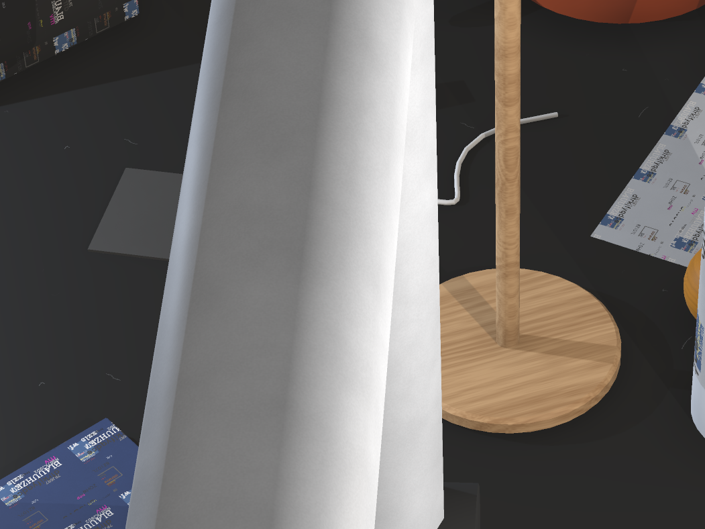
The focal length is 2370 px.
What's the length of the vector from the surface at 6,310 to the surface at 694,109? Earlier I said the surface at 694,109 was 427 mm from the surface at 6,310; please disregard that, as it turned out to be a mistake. 528 mm
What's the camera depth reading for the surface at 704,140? 1722 mm
